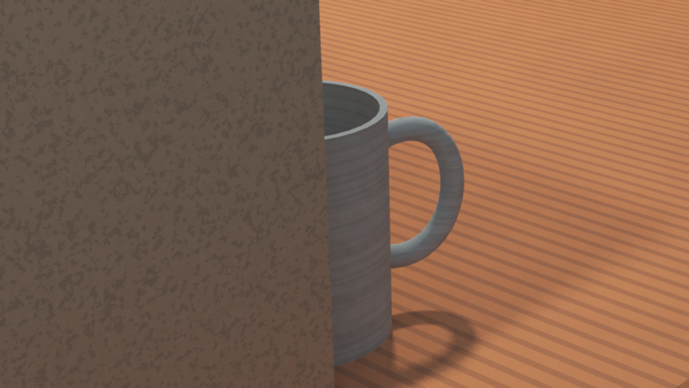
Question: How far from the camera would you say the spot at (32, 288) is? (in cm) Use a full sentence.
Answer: The depth of the spot at (32, 288) is 35.7 cm.

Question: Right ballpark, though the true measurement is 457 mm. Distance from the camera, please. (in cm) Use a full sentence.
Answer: The distance between the lens and the spot at (32, 288) is 45.7 cm.

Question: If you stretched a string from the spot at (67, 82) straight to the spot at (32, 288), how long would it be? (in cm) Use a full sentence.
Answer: The direct distance between the spot at (67, 82) and the spot at (32, 288) works out to 7.5 cm.

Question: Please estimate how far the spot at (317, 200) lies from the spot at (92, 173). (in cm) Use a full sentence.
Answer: The distance from the spot at (317, 200) to the spot at (92, 173) is 10.8 cm.

